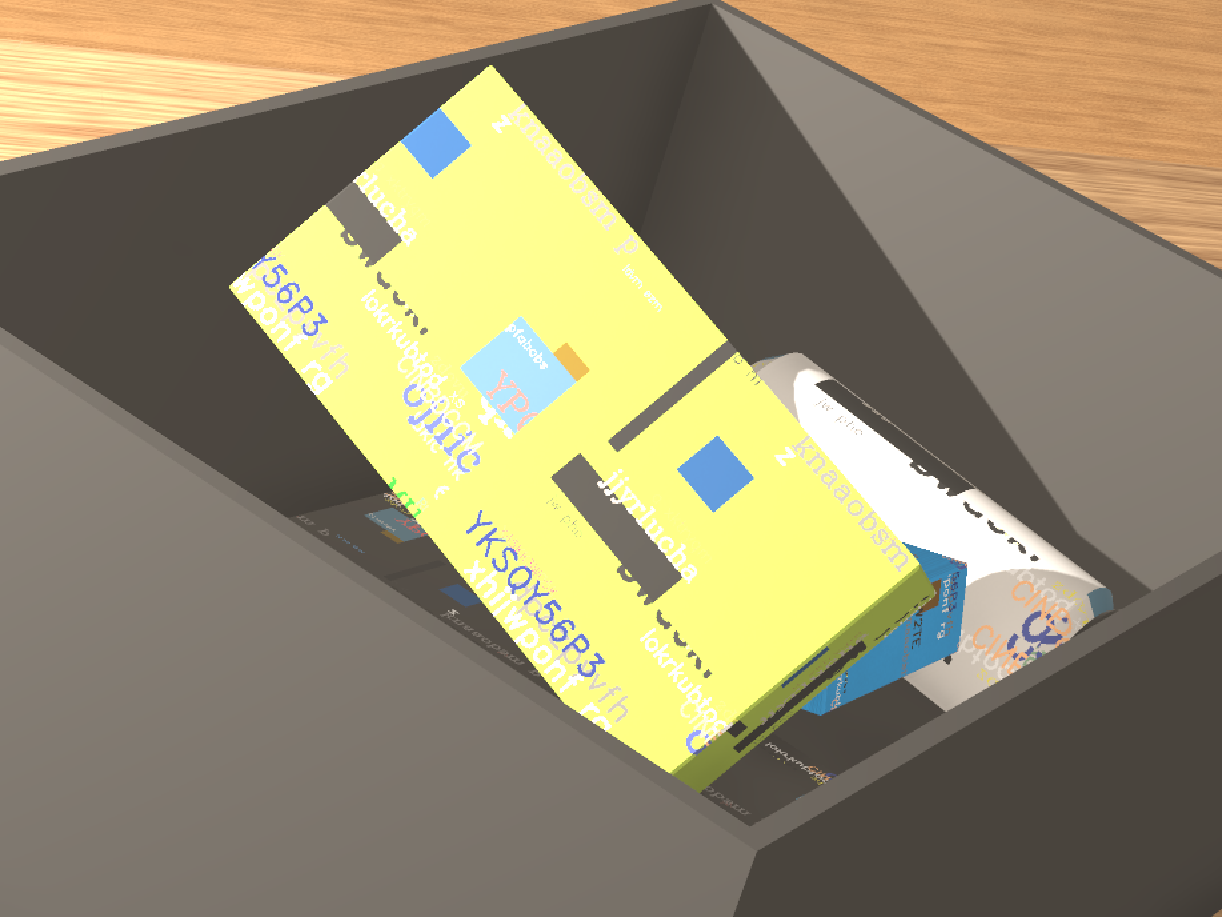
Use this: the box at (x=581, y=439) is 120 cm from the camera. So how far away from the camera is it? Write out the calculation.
Distance from the camera = 120.0 cm (your figure)
There's nothing to calculate: the depth is 120.0 cm.
